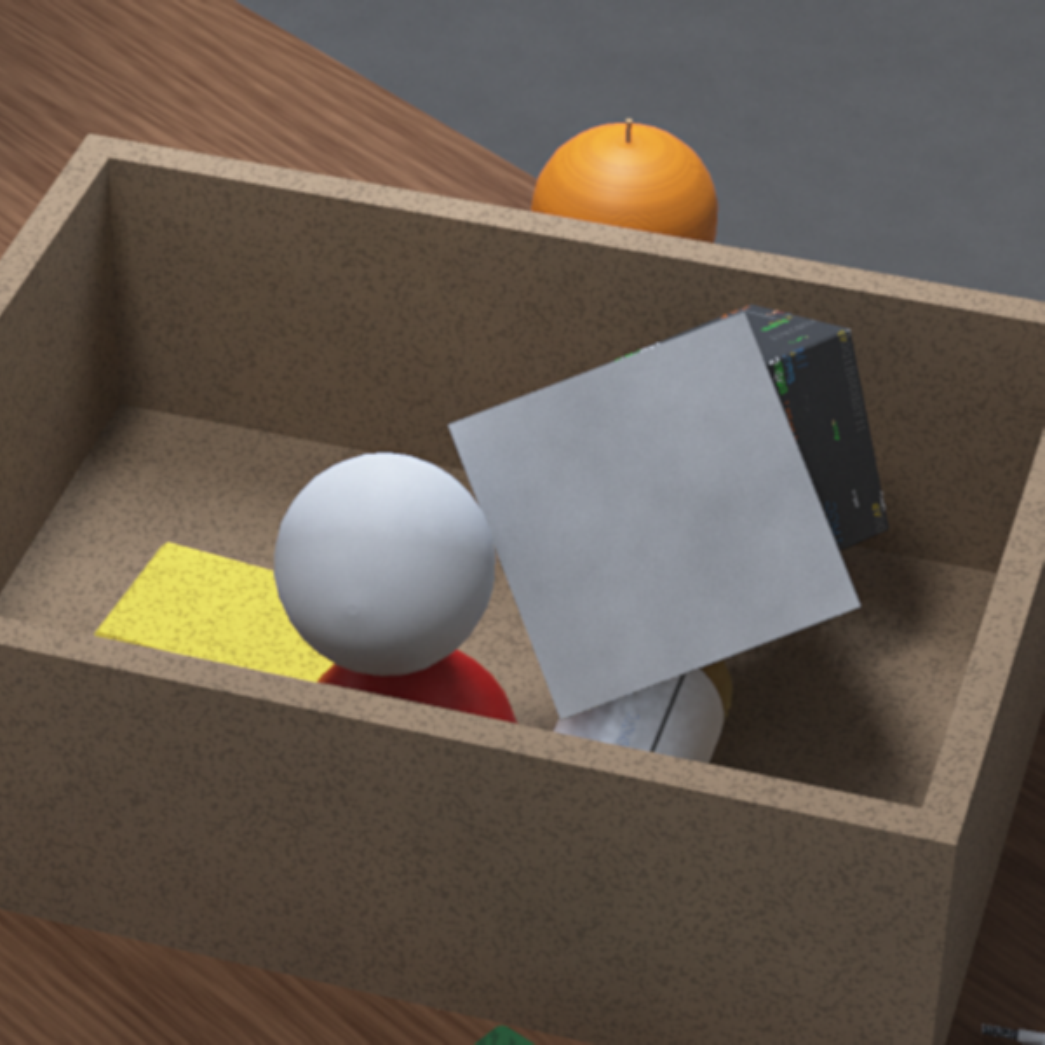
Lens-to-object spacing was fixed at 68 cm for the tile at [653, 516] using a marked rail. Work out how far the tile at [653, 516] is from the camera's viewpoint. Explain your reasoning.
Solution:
Distance from the camera = 68.0 cm, as given
Answer: 68.0 cm
